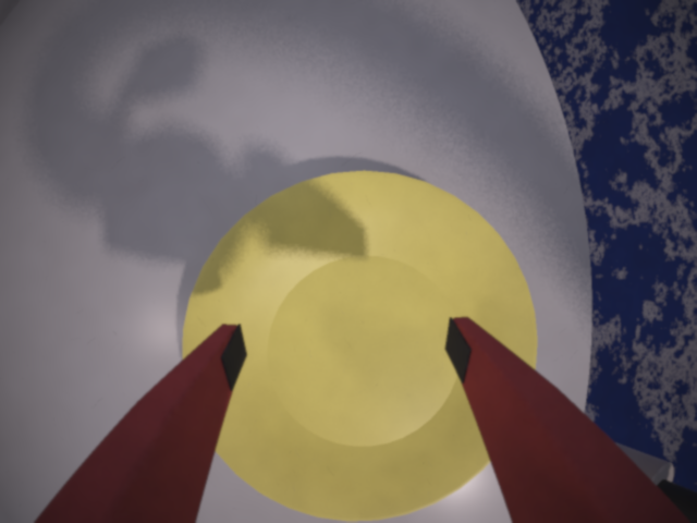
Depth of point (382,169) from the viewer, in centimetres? 18.7
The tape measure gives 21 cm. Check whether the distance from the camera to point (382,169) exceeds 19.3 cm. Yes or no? yes
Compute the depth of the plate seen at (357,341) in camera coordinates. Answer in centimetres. 18.7
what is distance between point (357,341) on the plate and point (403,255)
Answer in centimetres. 6.1
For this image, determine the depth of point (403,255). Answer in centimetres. 19.6
